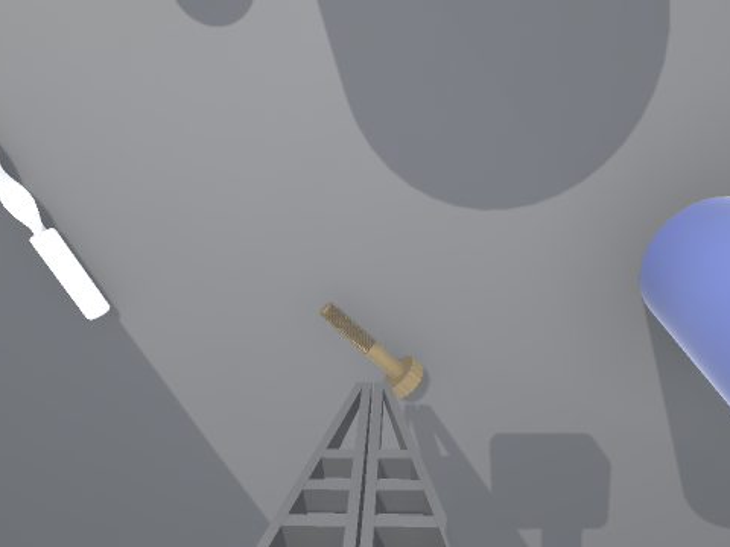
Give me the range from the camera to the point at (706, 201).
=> 16 cm
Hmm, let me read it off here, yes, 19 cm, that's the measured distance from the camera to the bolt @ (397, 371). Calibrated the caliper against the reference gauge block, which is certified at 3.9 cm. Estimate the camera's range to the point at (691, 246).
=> 15.7 cm
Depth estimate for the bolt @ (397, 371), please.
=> 19 cm
